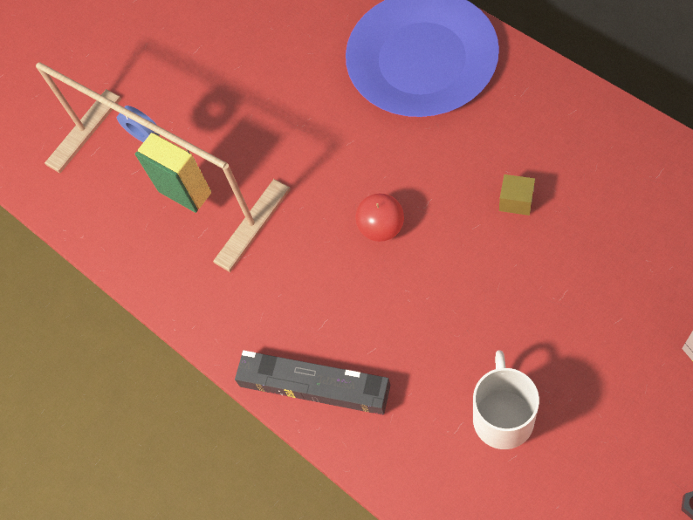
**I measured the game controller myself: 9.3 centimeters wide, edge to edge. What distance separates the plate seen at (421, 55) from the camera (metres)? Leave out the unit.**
1.56

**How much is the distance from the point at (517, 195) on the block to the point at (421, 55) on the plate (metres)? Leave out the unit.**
0.31

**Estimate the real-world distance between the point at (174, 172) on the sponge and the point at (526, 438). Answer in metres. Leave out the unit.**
0.6

